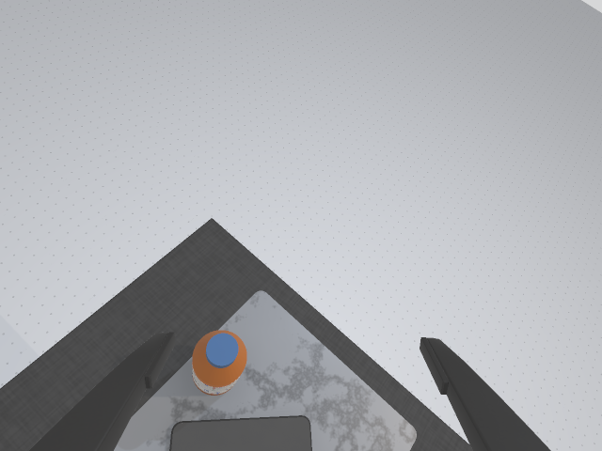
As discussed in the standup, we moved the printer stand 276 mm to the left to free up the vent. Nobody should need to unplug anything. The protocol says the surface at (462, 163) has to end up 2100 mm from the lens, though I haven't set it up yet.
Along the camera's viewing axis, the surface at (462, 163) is 2052 mm out.
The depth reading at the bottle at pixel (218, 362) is 361 mm.
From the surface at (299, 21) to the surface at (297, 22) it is 18 mm.
